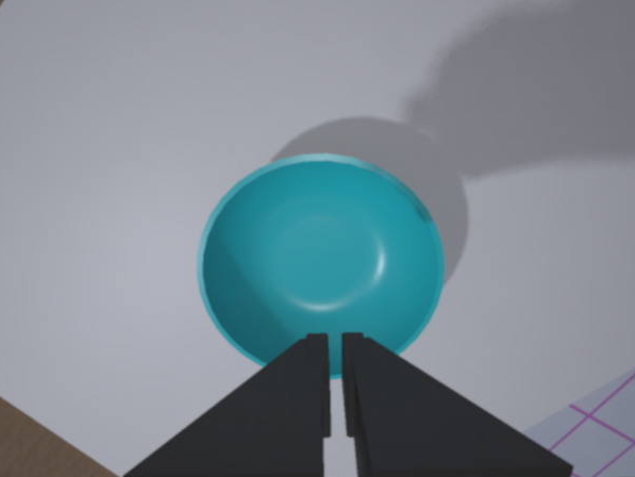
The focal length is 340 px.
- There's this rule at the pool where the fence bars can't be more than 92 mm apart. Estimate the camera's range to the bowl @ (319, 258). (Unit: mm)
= 199
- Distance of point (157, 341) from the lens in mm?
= 224
